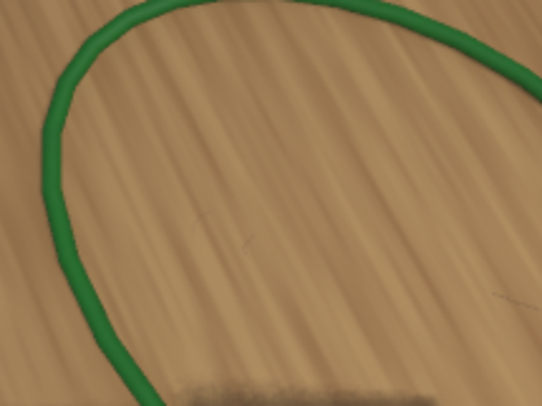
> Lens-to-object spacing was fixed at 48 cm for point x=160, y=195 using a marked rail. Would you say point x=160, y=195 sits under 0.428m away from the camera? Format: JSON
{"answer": false}
